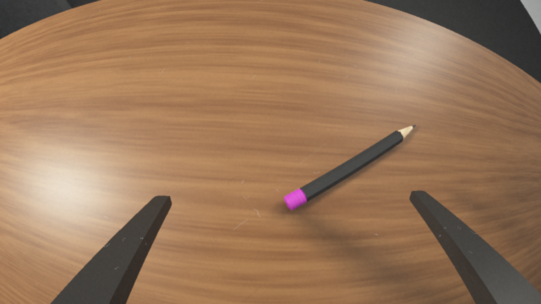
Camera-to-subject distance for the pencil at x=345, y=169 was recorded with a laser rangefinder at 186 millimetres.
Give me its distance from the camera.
186 millimetres
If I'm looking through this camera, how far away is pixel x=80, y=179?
About 178 millimetres
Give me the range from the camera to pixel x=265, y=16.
About 234 millimetres
